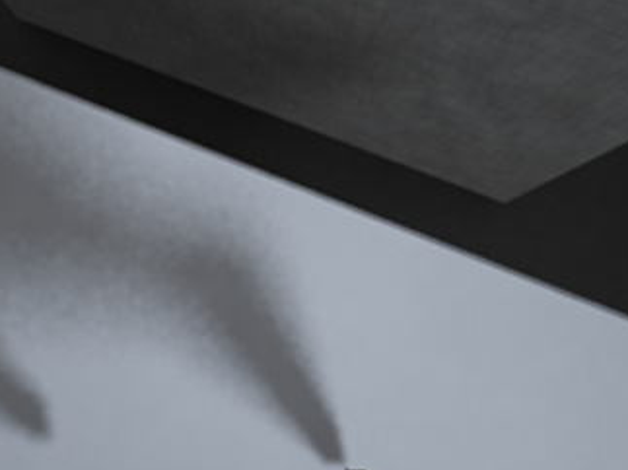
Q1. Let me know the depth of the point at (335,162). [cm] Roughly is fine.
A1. 101

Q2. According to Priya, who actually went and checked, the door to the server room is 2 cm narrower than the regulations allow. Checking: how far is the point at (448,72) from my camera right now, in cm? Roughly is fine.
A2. 65

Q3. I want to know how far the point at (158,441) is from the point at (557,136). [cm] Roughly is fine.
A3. 70

